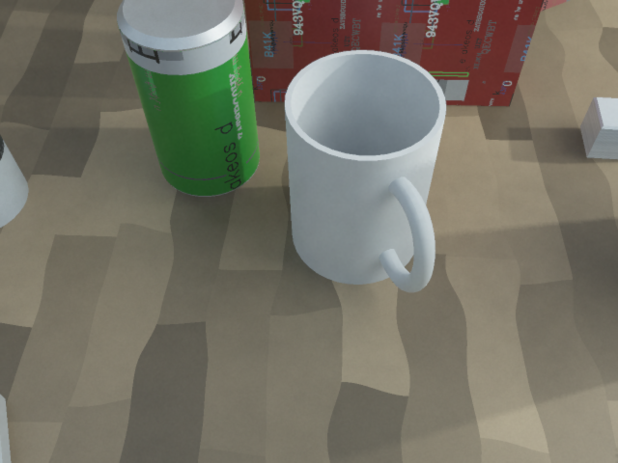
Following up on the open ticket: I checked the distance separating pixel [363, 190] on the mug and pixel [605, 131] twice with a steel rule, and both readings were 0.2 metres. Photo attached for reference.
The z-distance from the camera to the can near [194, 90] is 0.337 metres.
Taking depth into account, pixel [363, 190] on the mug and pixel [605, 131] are 0.2 metres apart.
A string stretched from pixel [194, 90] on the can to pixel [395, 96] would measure 0.109 metres.
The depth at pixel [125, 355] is 0.348 metres.
